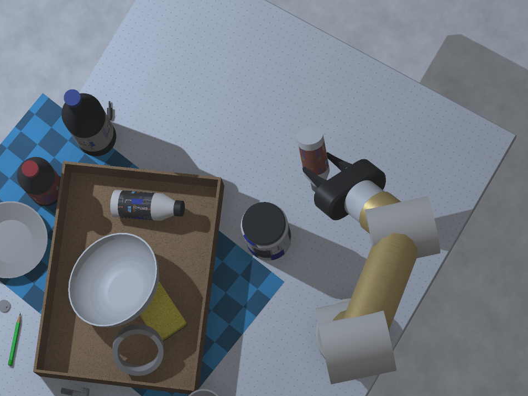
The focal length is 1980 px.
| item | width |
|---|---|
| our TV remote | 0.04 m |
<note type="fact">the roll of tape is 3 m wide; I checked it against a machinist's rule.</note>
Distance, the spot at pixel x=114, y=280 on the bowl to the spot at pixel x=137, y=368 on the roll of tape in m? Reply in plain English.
approx 0.17 m
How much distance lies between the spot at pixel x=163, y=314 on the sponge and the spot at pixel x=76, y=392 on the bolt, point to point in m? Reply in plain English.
approx 0.22 m
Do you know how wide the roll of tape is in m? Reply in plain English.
That 3 m doesn't fit this picture. I'd estimate 0.09 m.
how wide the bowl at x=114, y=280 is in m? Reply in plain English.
roughly 0.19 m
